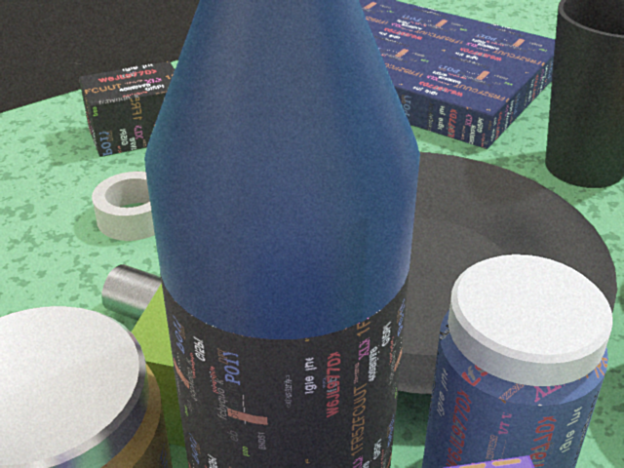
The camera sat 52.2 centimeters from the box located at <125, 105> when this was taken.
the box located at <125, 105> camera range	52.2 centimeters
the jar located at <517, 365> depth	25.4 centimeters
